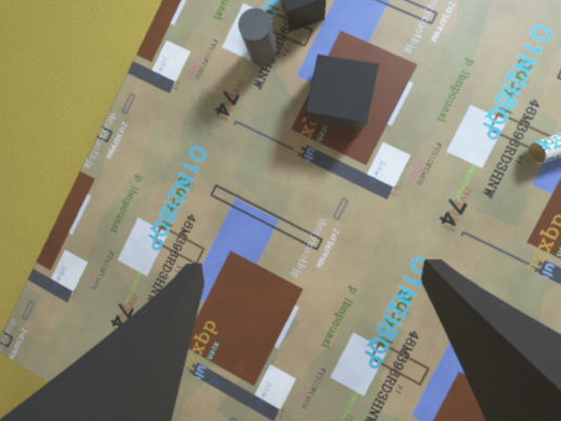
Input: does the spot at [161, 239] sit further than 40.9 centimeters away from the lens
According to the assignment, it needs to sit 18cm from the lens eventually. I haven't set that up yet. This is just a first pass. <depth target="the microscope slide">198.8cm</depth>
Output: no
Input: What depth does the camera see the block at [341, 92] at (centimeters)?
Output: 26
